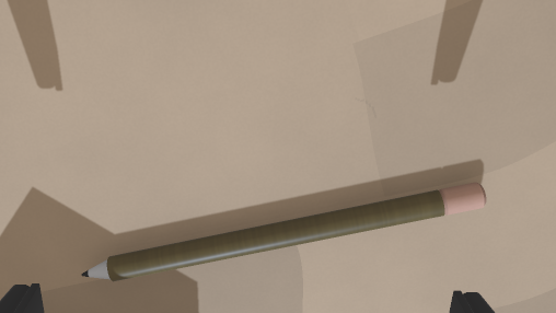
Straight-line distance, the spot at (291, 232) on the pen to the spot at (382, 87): 5.2 cm.
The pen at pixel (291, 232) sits 16.8 cm from the camera.
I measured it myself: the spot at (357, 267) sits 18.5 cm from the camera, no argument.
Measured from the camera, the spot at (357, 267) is 18.5 cm away.
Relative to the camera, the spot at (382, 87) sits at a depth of 15.9 cm.
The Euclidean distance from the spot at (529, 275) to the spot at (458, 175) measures 5 cm.
